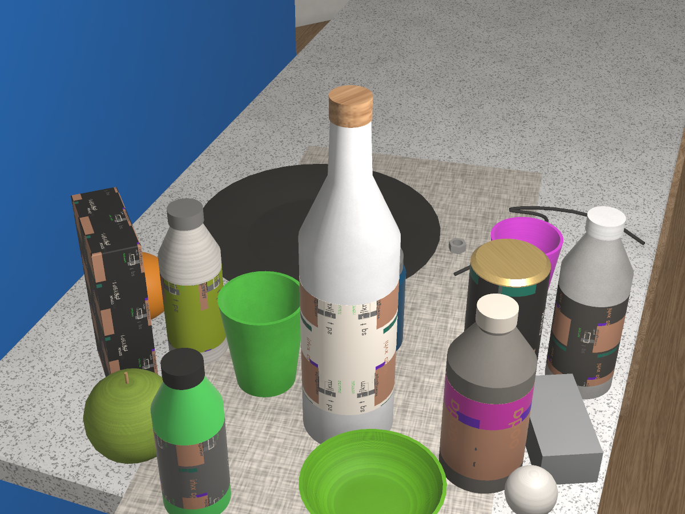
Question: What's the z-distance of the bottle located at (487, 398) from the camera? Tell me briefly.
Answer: The depth of the bottle located at (487, 398) is 76cm.

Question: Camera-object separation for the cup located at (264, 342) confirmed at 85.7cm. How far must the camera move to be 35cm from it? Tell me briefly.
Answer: That comes to 50.7cm.

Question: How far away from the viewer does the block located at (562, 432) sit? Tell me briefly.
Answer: In camera coordinates, the block located at (562, 432) has a depth of 82.5cm.

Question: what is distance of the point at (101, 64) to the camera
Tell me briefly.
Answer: The z-distance from the camera to the point at (101, 64) is 139.7cm.

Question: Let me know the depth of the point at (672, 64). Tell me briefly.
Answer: In camera coordinates, the point at (672, 64) has a depth of 145.3cm.

